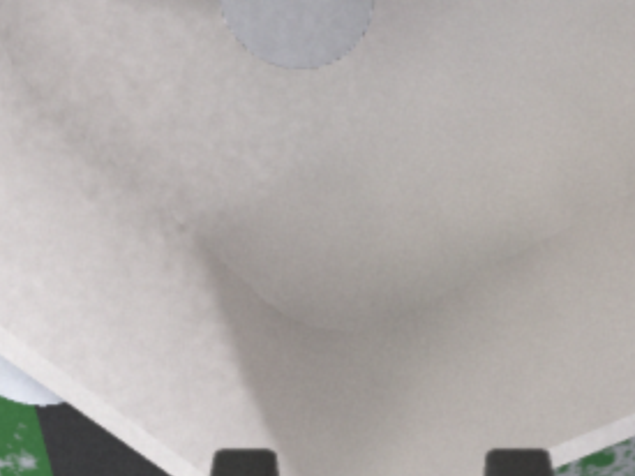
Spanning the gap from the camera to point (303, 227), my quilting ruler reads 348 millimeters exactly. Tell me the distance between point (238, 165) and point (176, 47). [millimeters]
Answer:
54
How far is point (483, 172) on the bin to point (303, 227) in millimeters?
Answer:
80
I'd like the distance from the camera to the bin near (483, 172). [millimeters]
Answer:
324
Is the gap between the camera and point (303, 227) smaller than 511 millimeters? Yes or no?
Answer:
yes
